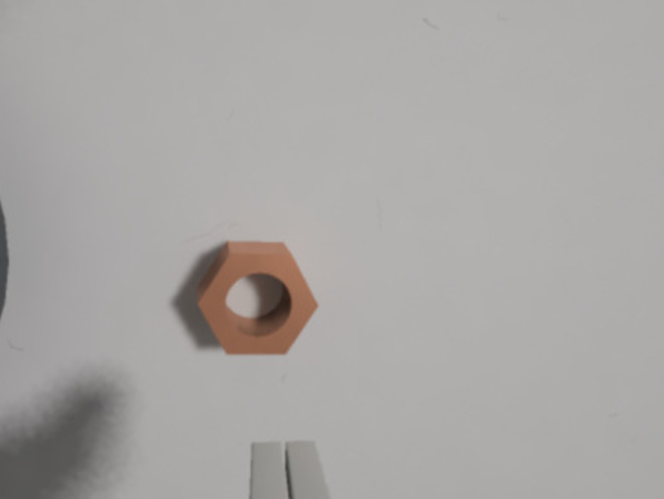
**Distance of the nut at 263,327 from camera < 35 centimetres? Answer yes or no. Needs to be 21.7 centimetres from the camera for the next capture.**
Yes

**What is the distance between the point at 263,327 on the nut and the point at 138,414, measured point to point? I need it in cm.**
6.6 centimetres

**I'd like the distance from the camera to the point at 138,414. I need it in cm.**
23.4 centimetres

